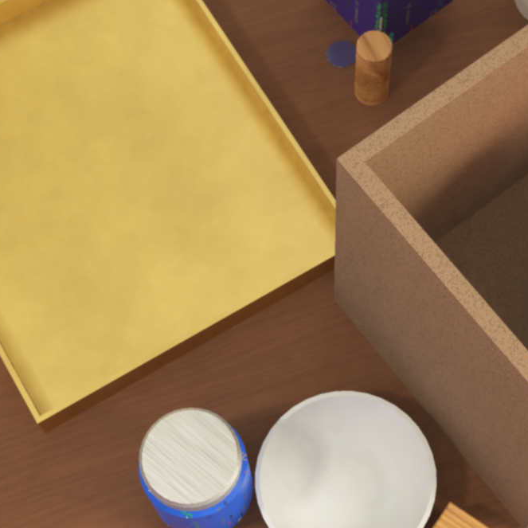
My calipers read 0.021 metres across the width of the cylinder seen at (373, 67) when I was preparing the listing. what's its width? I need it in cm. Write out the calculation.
Actual size: about 2.1 cm (given)
No estimate is needed, so the answer is 2.1 cm.
